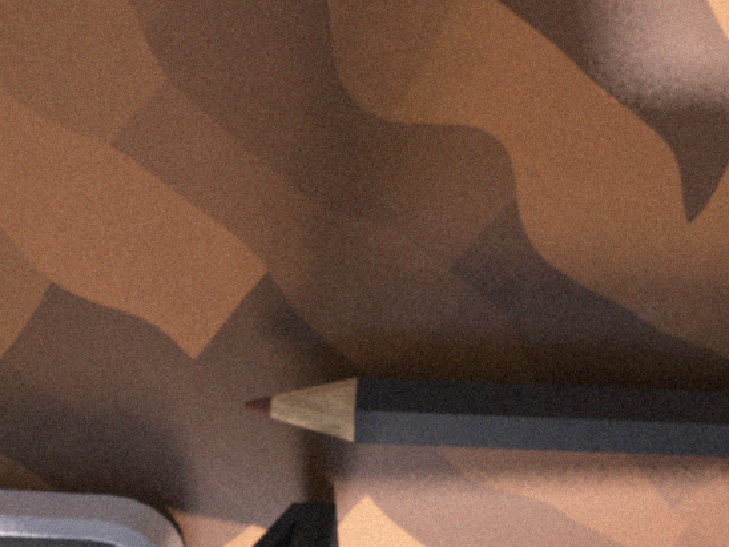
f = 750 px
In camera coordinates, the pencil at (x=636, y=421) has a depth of 3.5 inches.
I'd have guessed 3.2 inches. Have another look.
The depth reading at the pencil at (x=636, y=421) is 3.5 inches.
